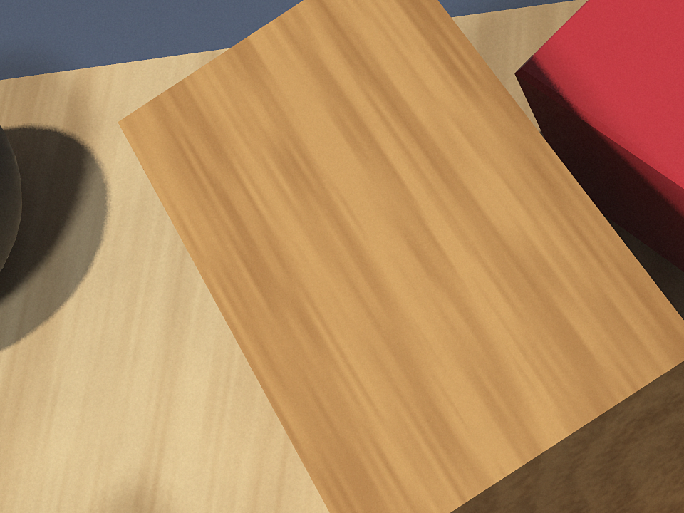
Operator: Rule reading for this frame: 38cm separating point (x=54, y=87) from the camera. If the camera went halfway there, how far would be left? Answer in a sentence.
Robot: It works out to 19cm.
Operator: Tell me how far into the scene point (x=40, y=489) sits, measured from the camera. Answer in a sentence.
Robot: The distance between the lens and point (x=40, y=489) is 32.7cm.
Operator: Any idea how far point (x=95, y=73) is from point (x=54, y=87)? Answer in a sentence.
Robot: Measured in 3D, the distance from point (x=95, y=73) to point (x=54, y=87) is 1cm.
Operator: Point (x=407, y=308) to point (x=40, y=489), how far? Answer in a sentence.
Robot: Point (x=407, y=308) and point (x=40, y=489) are 11.7cm apart.
